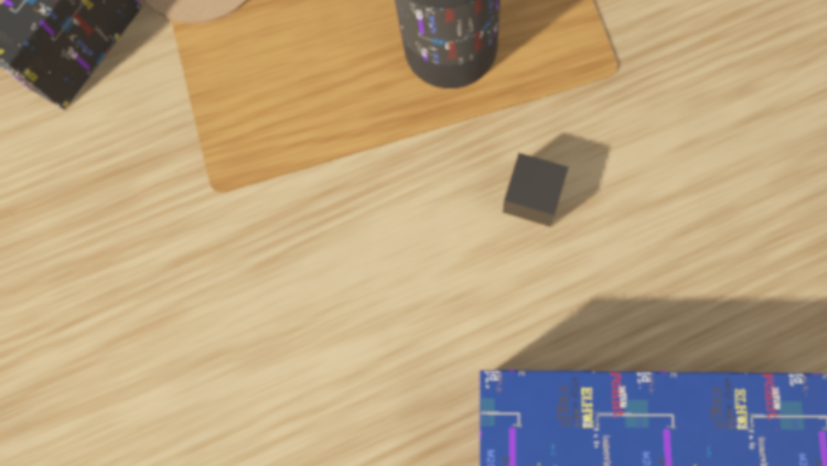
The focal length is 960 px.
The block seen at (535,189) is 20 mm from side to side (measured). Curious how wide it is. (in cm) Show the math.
True size = 2.0 cm (your figure)
No estimate is needed, so the answer is 2.0 cm.
